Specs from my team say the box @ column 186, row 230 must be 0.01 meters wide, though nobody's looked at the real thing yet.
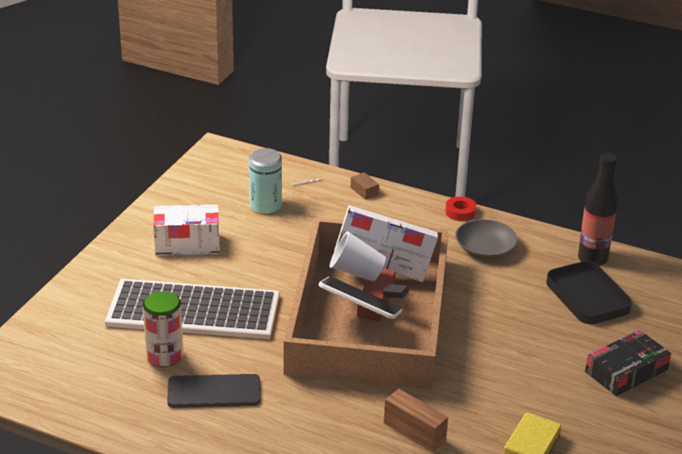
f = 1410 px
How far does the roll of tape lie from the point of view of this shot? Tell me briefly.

Estimated at 2.9 meters.

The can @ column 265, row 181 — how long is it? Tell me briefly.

0.13 meters.

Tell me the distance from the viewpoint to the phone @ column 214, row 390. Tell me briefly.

Roughly 2.41 meters from the viewpoint.

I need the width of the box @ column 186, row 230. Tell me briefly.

0.12 meters, roughly.

